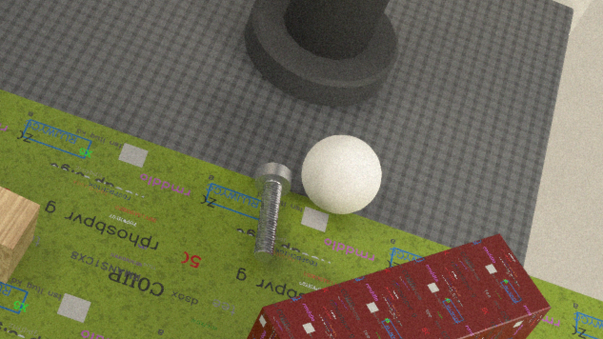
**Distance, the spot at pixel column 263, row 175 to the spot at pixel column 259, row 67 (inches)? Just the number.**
5.6

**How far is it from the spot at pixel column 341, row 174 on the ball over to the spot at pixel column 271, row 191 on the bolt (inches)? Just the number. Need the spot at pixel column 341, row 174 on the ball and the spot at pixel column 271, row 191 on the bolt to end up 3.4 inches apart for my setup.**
2.4

